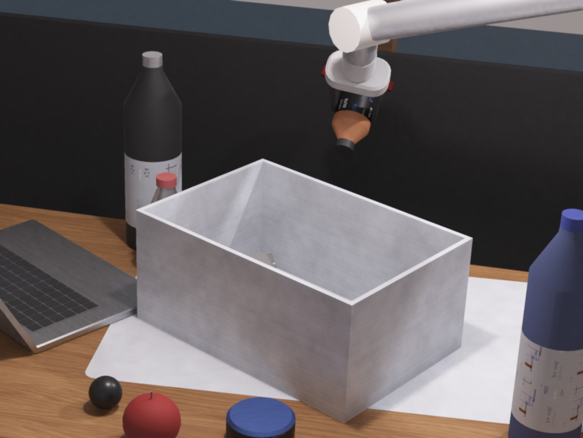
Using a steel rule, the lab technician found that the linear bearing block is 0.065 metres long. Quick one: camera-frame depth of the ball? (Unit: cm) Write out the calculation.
Physical size ~ 4.2 cm
Opposite edges: (93, 380), (117, 404)
Apparent size = sqrt((117 - 93)**2 + (404 - 380)**2) = 34 px
Focal length ~ 1330 px
Depth = focal length * physical size / apparent size = 1330 * 4.2 / 34 = 164.3 cm
